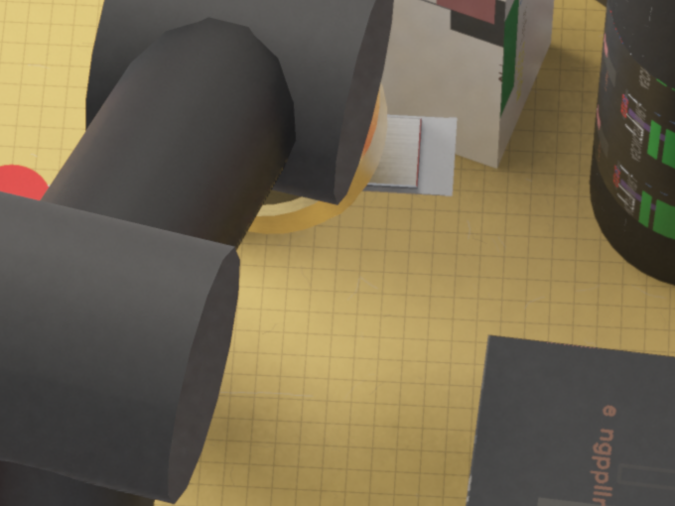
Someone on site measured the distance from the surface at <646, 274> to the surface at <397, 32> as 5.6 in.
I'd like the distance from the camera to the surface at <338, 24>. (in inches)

46.5 in

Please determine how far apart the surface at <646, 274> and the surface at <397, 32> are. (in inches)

5.6 in

